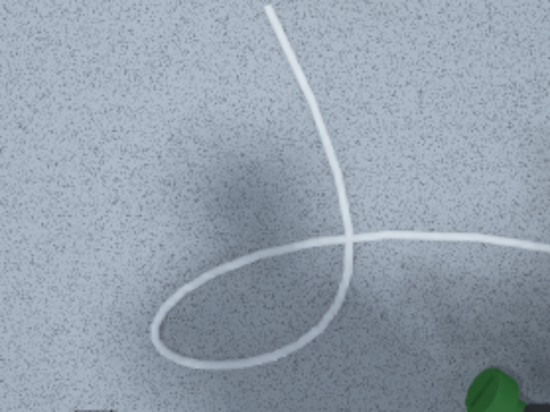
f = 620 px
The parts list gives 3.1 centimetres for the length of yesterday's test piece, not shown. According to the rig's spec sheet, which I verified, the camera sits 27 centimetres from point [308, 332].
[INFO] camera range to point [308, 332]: 27 centimetres
